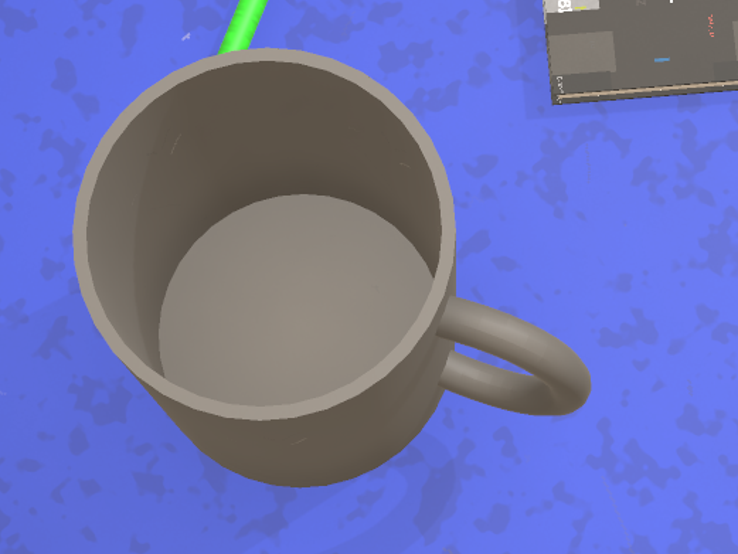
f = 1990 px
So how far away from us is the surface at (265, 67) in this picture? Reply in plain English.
Around 44.5 cm.
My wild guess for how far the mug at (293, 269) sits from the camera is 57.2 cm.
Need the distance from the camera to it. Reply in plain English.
Somewhere near 54.1 cm.
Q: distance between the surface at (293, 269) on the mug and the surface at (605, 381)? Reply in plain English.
Close to 8.9 cm.
